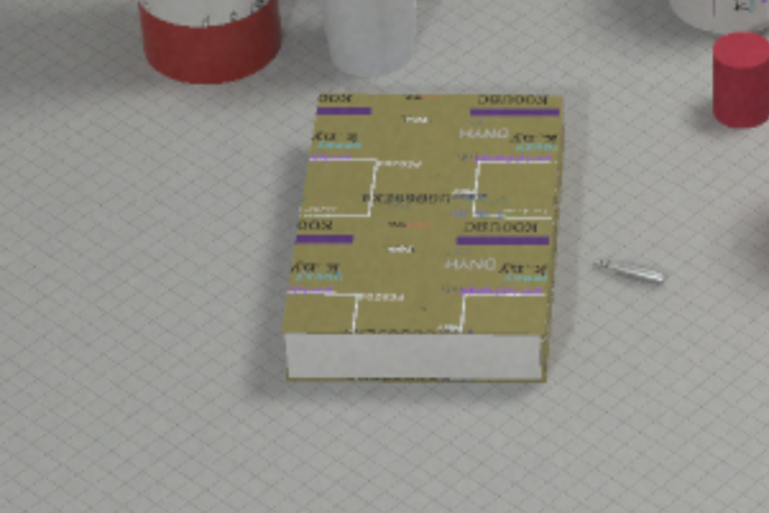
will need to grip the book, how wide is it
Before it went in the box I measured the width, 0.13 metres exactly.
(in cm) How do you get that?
Physical size = 13.0 cm (from the question)
Answer: 13.0 cm
